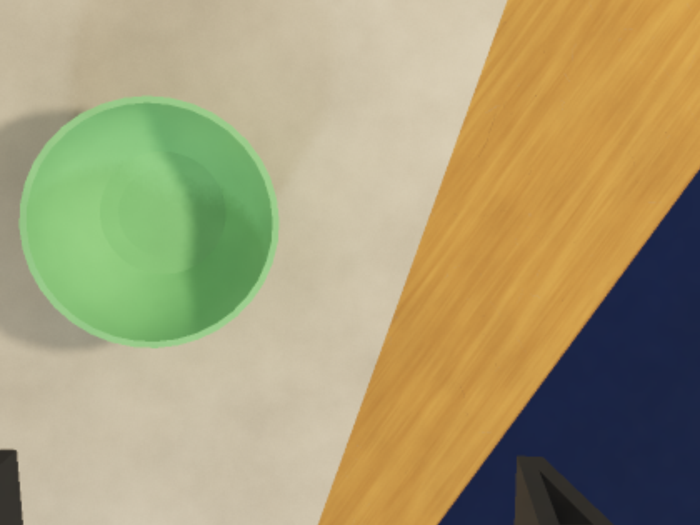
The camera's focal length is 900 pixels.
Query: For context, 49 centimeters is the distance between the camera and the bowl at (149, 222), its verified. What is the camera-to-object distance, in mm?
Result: Depth: 490 mm.
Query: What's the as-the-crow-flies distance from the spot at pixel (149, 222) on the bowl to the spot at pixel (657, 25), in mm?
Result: It comes to 303 mm.
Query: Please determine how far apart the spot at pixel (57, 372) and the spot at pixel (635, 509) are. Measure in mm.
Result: Straight line: 663 mm.
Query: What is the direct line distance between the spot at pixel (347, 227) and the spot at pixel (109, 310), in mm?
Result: I get 134 mm.
